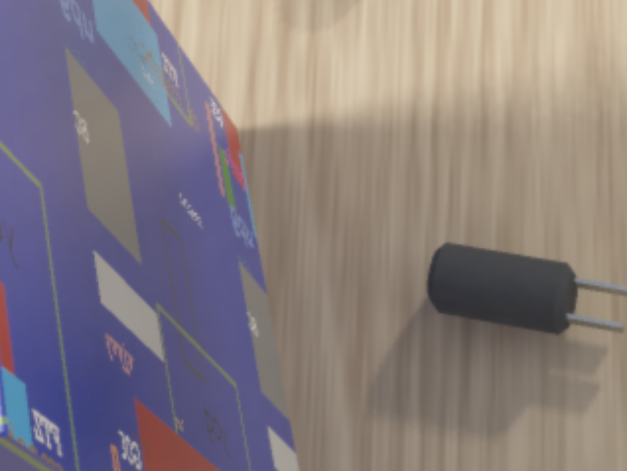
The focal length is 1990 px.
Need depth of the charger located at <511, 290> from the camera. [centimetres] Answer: Around 66.2 centimetres
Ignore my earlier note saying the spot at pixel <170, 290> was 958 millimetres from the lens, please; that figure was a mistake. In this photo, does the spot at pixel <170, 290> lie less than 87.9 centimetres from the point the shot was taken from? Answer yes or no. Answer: Yes
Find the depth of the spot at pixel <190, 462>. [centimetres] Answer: Around 54 centimetres
